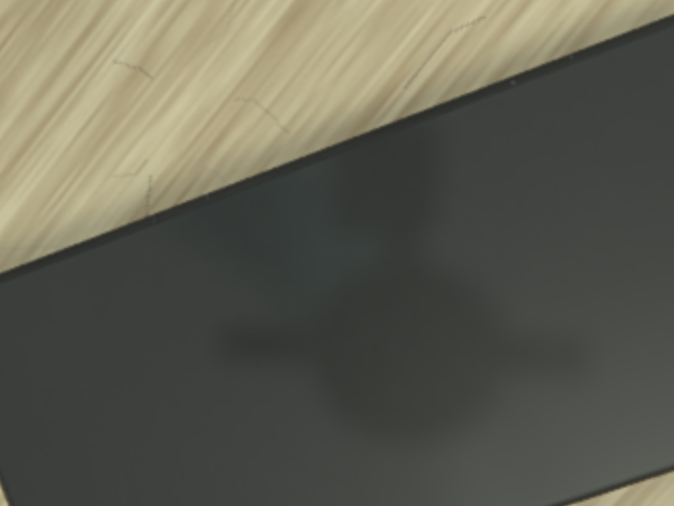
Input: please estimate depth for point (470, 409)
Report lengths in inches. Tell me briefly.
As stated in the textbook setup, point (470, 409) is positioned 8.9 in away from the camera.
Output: 8.9 in.
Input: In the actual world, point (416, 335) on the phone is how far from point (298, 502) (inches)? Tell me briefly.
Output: Straight line: 1.8 in.
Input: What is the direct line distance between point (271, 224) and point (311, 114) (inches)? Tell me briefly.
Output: It comes to 1.1 in.
